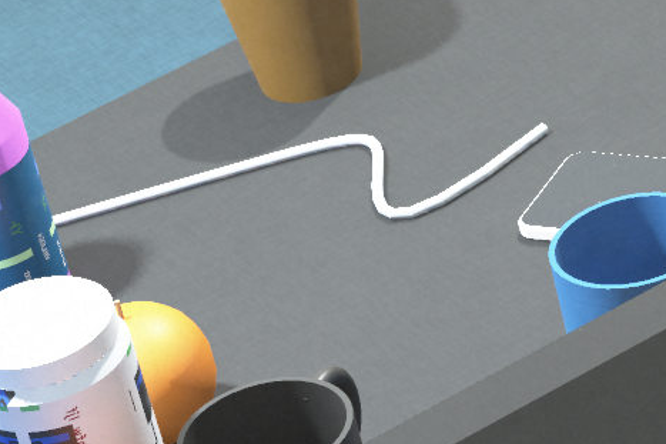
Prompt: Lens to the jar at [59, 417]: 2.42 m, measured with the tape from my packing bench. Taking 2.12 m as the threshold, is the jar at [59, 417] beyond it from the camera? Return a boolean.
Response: True

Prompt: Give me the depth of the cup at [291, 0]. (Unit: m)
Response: The camera is 2.92 m from the cup at [291, 0].

